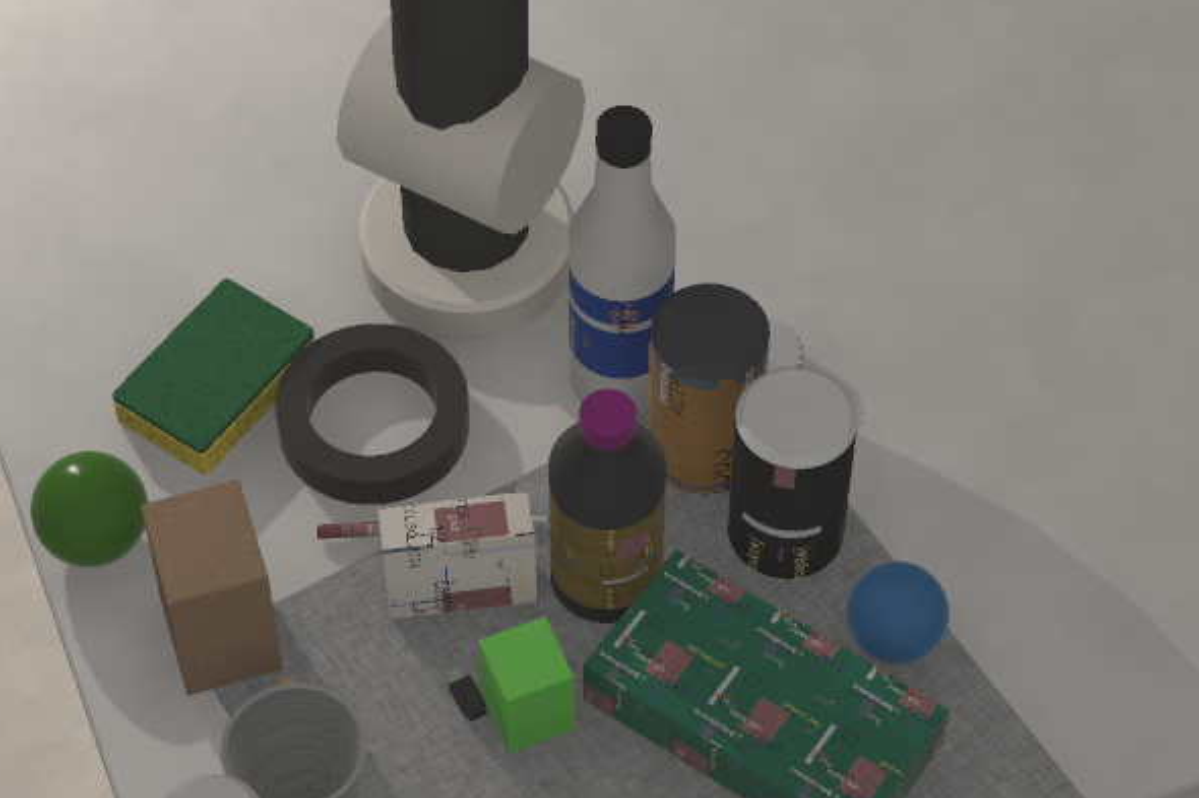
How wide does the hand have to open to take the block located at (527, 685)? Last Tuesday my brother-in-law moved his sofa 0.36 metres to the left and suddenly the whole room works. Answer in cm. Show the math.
Depth ≈ 162.3 cm
Edges: (486, 699), (570, 668)
Size in the image = √((570 − 486)² + (699 − 668)²) = 90 px
Focal length ≈ 3050 px
True size = depth × size in the image ÷ focal length = 162.3 × 90 ÷ 3050 = 4.8 cm
